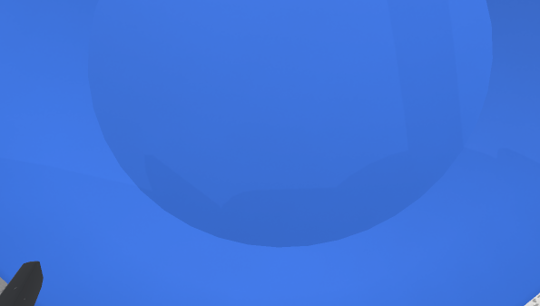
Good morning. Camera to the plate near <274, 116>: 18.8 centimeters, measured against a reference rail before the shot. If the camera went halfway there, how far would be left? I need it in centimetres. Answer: 9.4 centimeters
